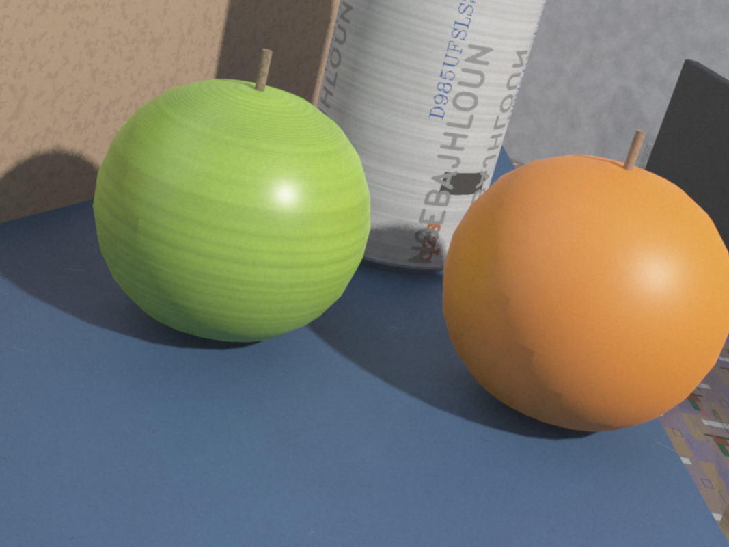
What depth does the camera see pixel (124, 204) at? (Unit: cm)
23.1

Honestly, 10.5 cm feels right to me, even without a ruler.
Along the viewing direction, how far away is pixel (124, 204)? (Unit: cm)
23.1

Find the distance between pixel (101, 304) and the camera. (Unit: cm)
26.4

